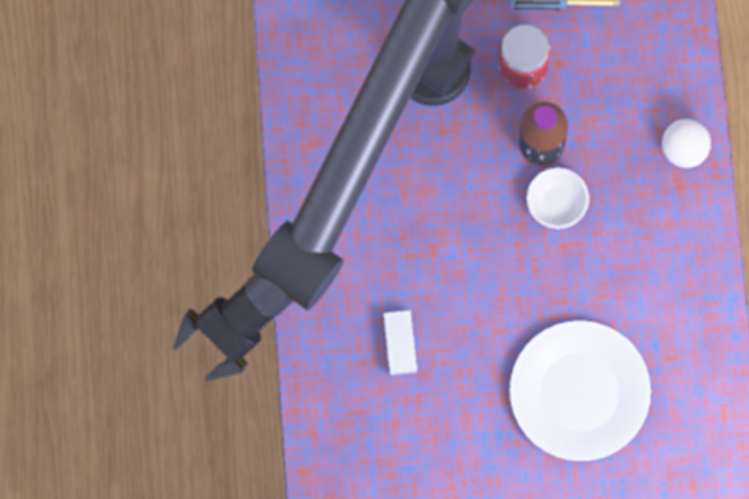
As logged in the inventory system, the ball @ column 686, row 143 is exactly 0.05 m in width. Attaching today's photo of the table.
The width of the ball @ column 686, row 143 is 0.05 m.
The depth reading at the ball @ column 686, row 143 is 3.01 m.
